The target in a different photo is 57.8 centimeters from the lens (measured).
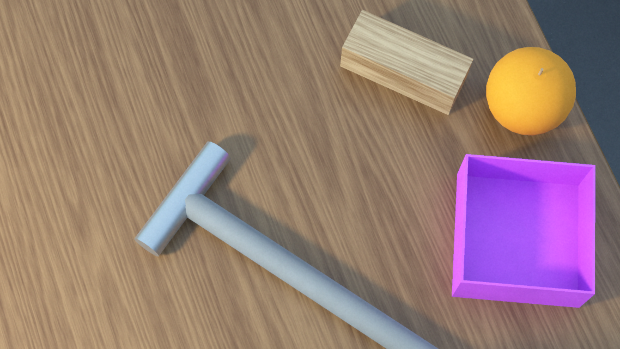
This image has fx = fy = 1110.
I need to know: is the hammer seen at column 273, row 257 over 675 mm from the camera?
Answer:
Yes
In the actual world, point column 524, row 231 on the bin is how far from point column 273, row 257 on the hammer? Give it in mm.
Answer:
229 mm
